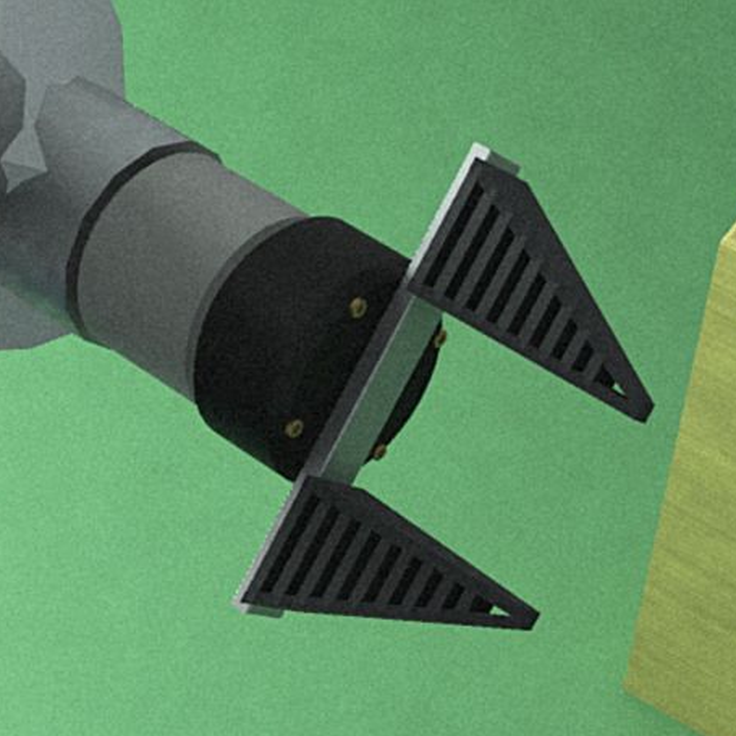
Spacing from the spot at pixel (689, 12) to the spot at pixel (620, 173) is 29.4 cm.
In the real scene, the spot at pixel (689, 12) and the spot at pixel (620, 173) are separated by 29.4 cm, point to point.
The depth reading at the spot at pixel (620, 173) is 302.7 cm.
